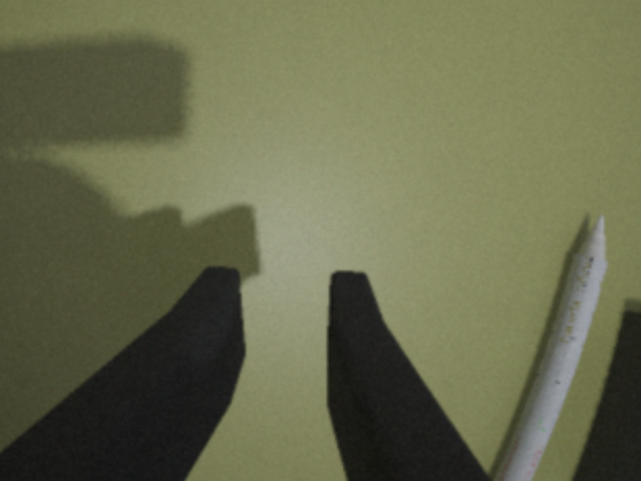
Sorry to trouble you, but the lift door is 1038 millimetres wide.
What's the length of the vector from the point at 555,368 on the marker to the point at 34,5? 236 millimetres or so.
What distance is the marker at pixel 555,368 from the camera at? Close to 177 millimetres.
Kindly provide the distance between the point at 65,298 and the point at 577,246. Roughly 200 millimetres.
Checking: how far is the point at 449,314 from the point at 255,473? Somewhere around 93 millimetres.
